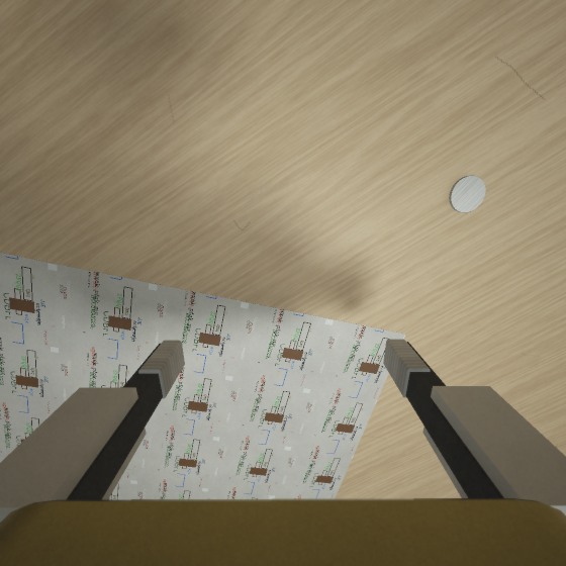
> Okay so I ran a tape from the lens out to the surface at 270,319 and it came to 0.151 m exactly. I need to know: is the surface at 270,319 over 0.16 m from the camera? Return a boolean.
false
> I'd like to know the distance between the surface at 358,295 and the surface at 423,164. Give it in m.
0.074 m
